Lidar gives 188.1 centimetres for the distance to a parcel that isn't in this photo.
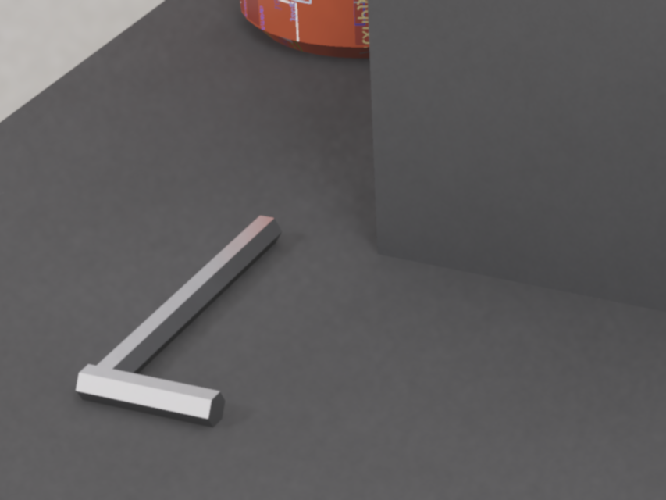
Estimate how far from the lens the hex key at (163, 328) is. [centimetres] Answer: I'd say 51.2 centimetres.
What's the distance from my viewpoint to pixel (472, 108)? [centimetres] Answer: Close to 52.2 centimetres.
